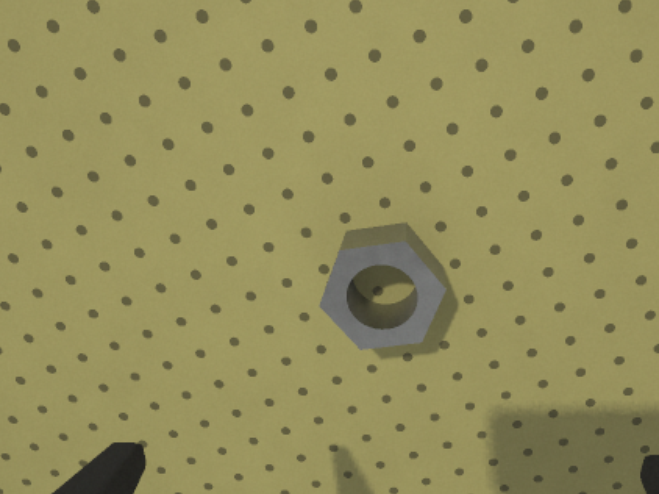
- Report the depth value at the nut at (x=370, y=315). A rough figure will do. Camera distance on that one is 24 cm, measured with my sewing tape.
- 24 cm.
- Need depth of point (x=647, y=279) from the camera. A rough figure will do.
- 23 cm.
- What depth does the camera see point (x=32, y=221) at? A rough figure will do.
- 26 cm.
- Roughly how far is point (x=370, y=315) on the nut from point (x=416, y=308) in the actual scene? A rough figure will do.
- 2 cm.
